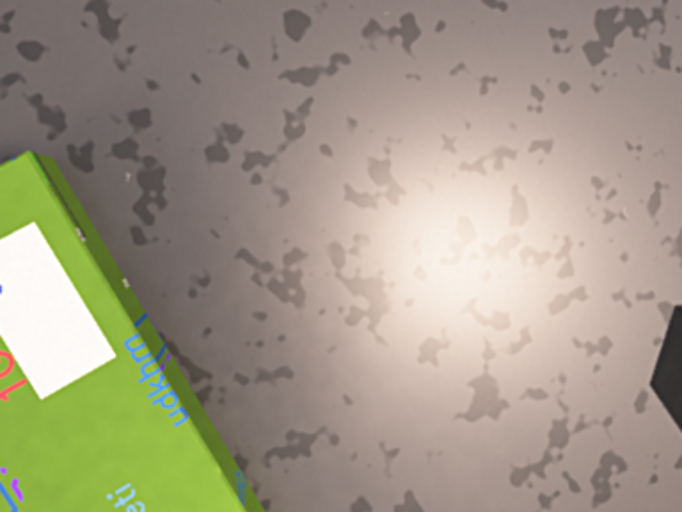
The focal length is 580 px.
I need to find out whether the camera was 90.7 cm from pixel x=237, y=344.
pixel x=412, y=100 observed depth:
18.8 cm.
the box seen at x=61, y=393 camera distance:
15.6 cm.
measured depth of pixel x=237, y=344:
18.4 cm.
